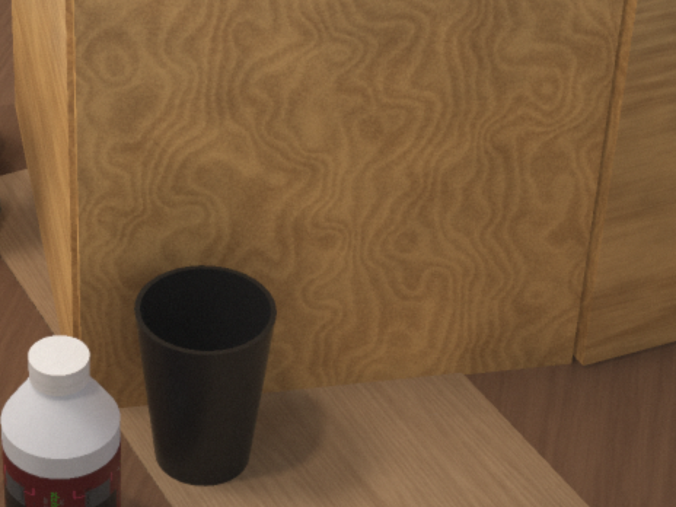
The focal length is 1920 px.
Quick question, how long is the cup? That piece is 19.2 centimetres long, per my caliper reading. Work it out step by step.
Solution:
Real span = 19.2 cm (your figure)
Answer: 19.2 cm
